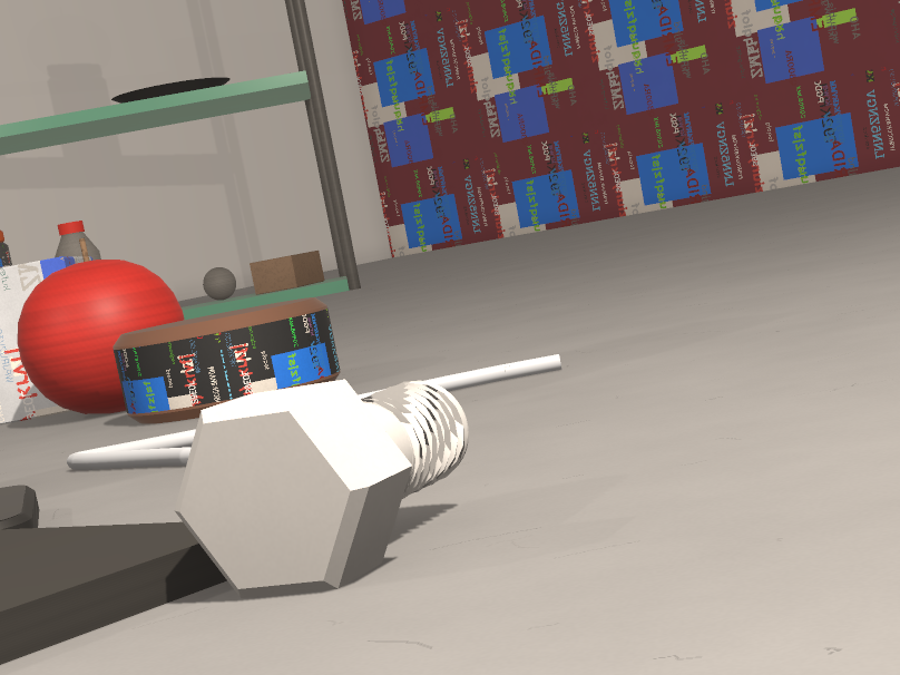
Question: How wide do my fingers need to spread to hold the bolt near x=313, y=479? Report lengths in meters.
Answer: approximately 0.032m

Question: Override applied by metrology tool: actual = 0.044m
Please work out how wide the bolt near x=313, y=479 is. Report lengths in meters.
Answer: 0.044m

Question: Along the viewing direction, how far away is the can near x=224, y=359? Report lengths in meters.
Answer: approximately 0.867m

